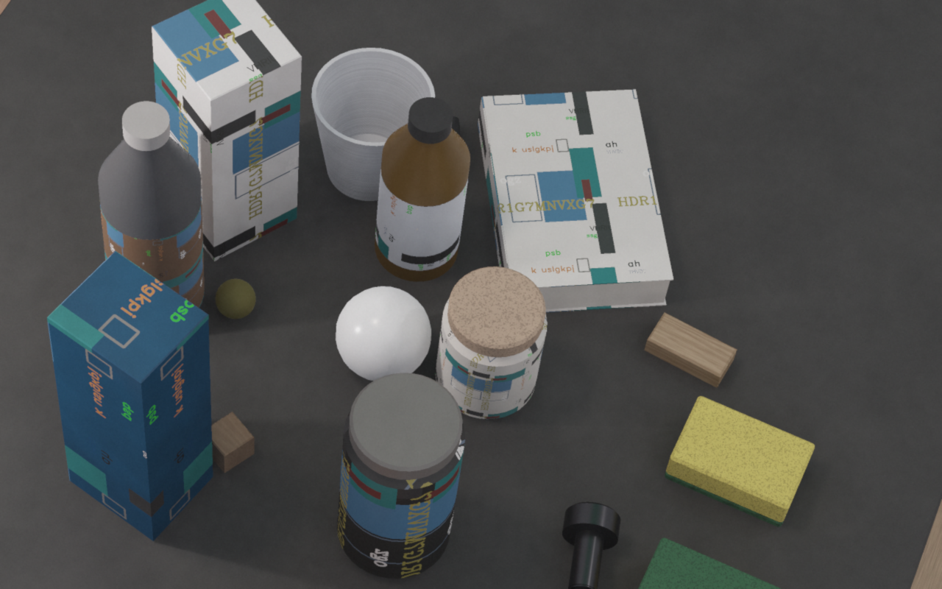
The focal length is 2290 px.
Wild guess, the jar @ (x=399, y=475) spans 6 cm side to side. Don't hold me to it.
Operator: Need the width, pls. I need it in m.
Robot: Just about 0.07 m.
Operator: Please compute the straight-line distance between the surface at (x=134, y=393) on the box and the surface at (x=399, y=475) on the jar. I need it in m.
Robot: I'd say 0.17 m.
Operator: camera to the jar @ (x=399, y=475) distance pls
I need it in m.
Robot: Its depth is about 1.41 m.
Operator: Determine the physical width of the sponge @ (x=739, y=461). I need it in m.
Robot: The sponge @ (x=739, y=461): about 0.06 m.
